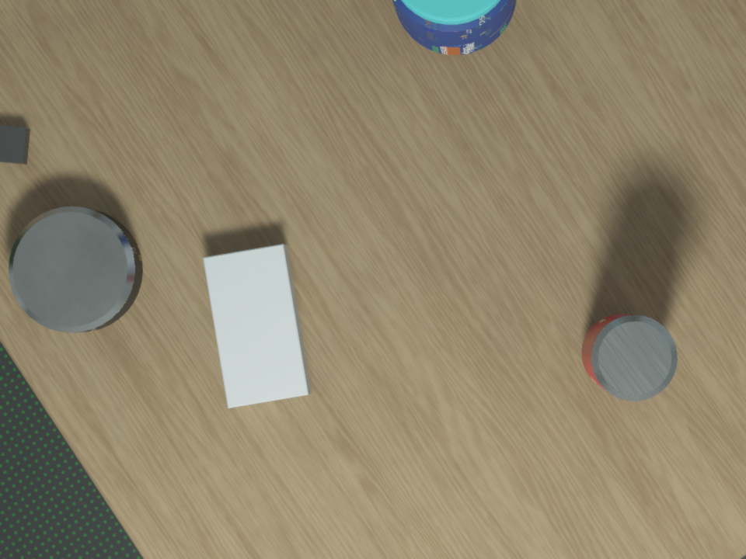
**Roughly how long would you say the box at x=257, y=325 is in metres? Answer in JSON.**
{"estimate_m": 0.103}

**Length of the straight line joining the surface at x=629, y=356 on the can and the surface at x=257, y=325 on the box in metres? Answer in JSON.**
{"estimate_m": 0.268}

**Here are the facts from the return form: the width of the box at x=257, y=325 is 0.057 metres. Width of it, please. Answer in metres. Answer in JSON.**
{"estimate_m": 0.057}

